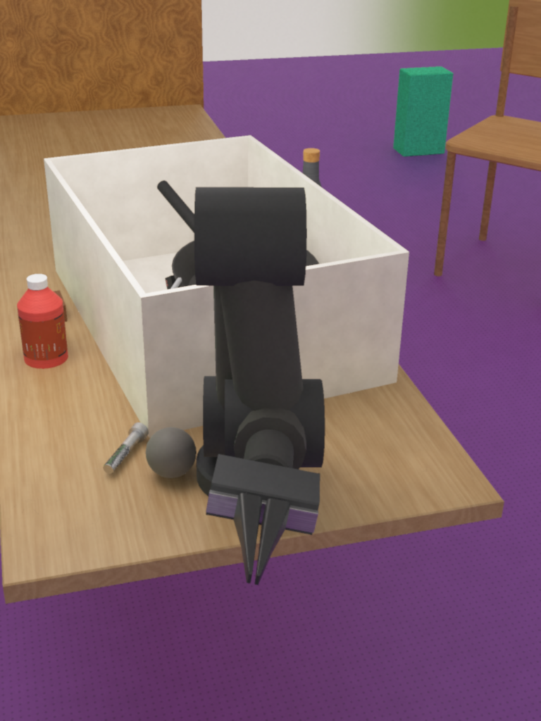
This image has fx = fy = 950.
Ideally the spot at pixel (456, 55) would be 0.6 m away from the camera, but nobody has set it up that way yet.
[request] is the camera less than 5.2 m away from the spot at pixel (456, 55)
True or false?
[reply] False
